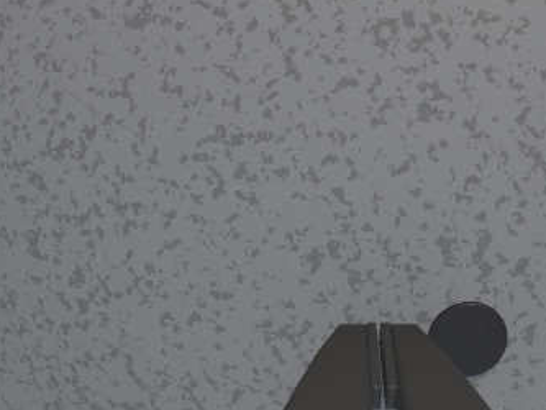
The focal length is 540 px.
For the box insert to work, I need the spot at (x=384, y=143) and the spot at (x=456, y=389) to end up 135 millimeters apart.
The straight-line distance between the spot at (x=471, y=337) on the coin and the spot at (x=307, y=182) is 56 millimeters.
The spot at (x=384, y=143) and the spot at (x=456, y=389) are 58 millimeters apart.
